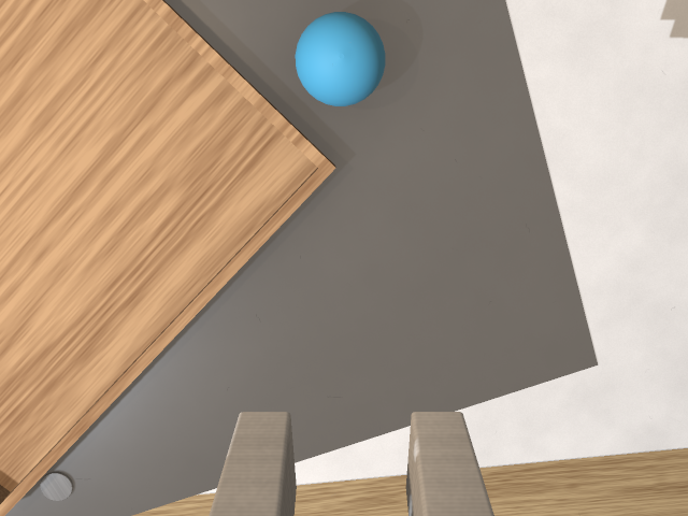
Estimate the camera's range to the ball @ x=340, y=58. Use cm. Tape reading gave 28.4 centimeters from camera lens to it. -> The ball @ x=340, y=58 sits 28.4 centimeters from the camera.
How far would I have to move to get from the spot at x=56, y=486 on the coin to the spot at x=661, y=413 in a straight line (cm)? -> Taking depth into account, the spot at x=56, y=486 on the coin and the spot at x=661, y=413 are 38.2 centimeters apart.
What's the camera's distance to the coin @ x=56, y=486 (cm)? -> Along the camera's viewing axis, the coin @ x=56, y=486 is 37.8 centimeters out.
